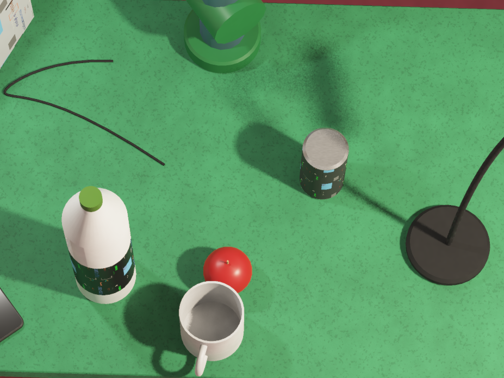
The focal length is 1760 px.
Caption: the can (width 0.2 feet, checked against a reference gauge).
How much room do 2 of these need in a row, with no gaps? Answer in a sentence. That comes to 0.4 feet.
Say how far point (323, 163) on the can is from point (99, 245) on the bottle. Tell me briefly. Straight line: 1.1 feet.
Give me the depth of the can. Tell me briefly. Depth: 7.8 feet.
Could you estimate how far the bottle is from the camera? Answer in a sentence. The depth is 7.2 feet.
